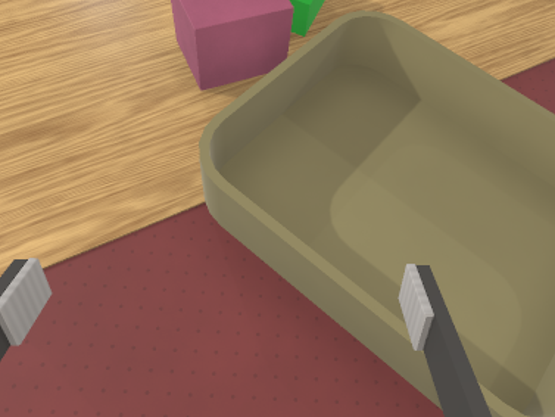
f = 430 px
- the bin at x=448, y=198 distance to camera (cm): 34
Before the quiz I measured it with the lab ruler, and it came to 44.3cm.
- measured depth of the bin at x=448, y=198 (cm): 44.3
